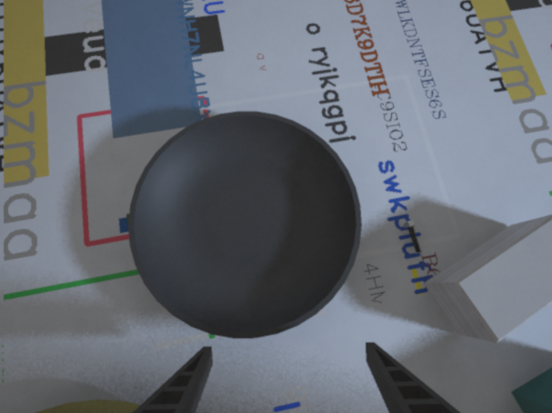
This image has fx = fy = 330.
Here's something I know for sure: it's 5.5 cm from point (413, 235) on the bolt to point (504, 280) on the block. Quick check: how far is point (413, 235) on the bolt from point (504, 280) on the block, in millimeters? The answer is 55 mm.
